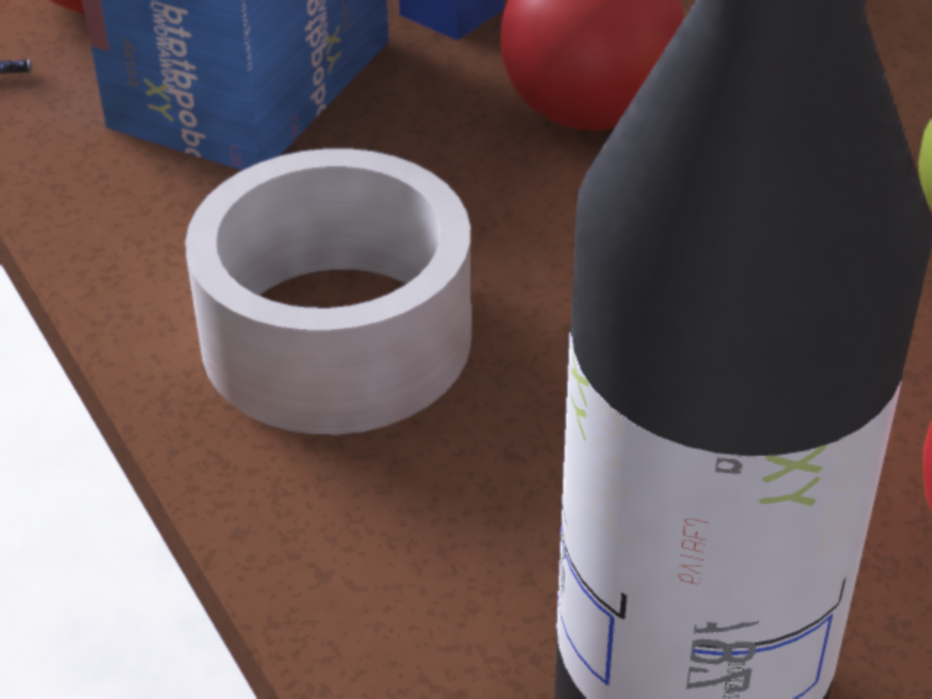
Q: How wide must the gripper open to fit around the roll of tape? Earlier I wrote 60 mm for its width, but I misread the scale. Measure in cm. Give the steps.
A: Distance from the camera: about 57.6 cm
Opposite edges: (192, 291), (469, 291)
Size in pixels = 469 - 192 = 277 px
Focal length: about 1720 px
Real size = distance from the camera * size in pixels / focal length = 57.6 * 277 / 1720 = 9.3 cm
